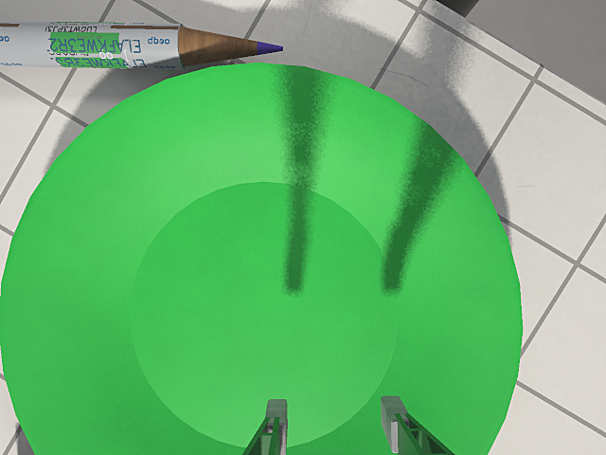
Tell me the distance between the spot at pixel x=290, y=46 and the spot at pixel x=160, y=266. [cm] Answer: 11 centimetres
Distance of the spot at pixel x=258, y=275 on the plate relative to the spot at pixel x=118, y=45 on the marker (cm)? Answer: 10.7 centimetres
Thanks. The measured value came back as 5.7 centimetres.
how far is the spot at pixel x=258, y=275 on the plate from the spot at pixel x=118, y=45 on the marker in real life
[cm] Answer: 5.7 centimetres
